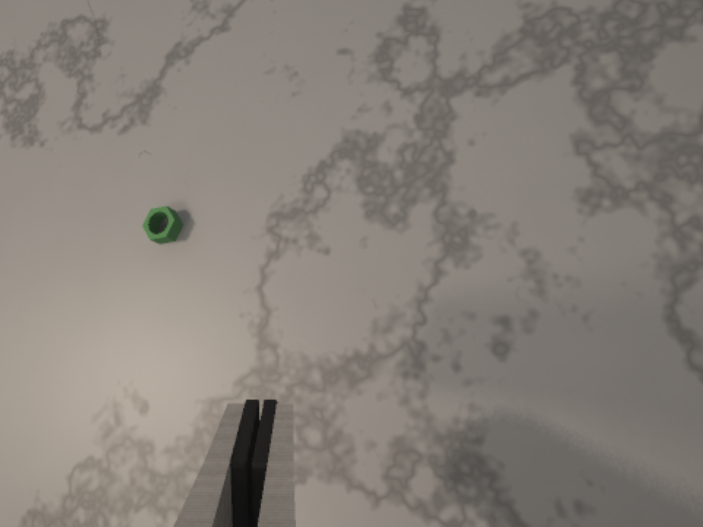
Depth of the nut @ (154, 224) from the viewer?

16.8 cm

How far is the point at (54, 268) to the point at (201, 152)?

6.1 cm

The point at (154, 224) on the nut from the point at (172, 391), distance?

5 cm

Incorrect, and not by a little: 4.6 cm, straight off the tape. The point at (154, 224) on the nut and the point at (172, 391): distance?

4.6 cm

